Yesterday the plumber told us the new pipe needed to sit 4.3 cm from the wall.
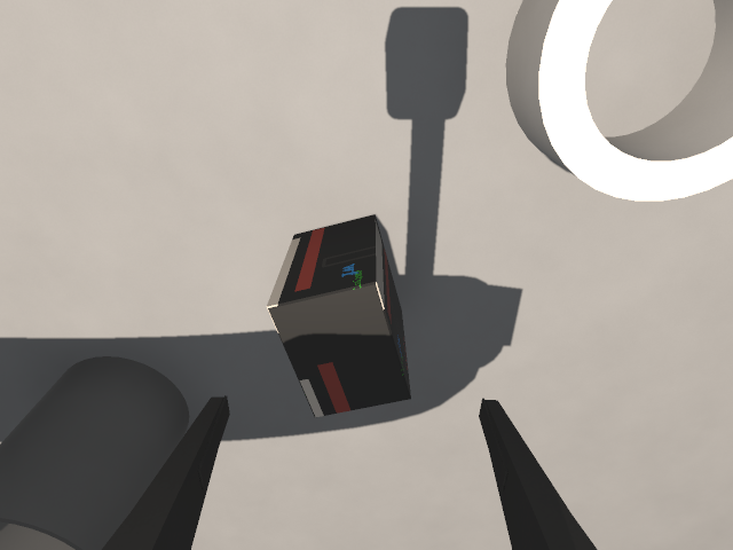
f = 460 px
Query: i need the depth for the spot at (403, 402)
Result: Approximately 31.2 cm
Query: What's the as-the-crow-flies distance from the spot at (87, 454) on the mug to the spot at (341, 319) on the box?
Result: Approximately 16 cm
